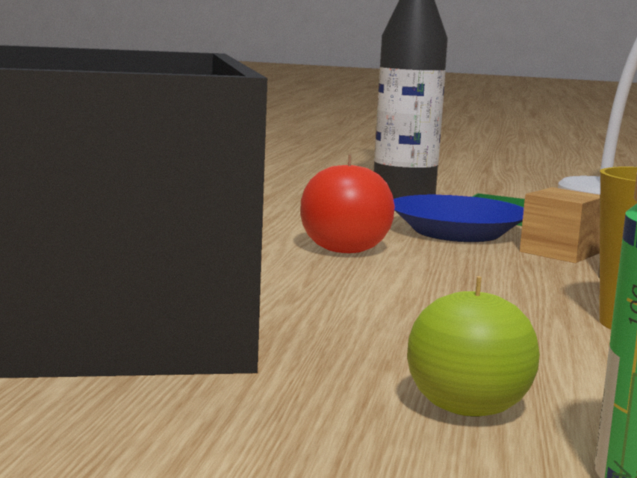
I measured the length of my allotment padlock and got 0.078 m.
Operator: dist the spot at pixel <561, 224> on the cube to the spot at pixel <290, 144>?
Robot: 0.749 m.
